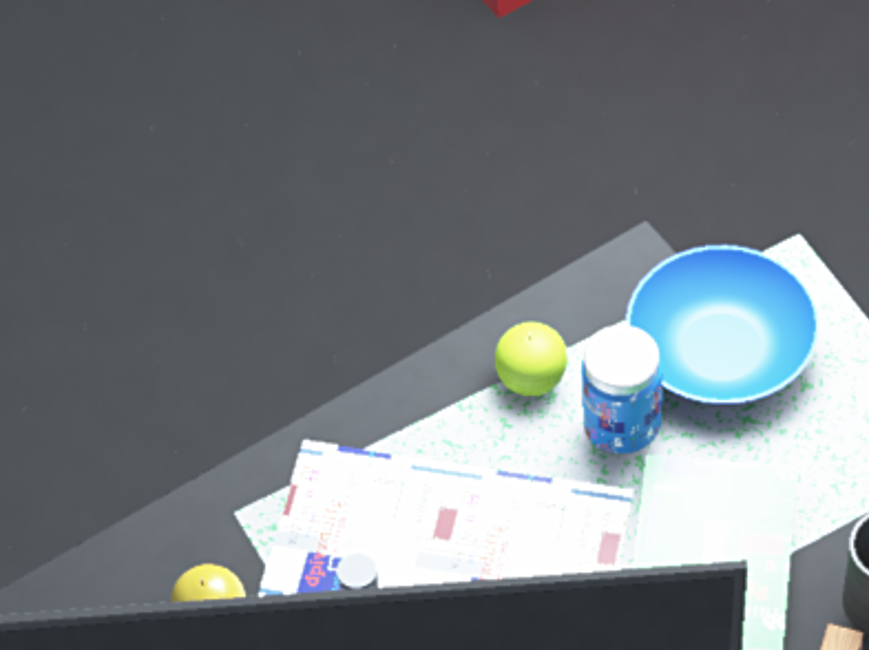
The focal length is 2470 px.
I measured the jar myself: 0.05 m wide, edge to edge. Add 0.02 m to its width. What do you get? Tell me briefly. That comes to 0.07 m.
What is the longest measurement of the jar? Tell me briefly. 0.09 m end to end.
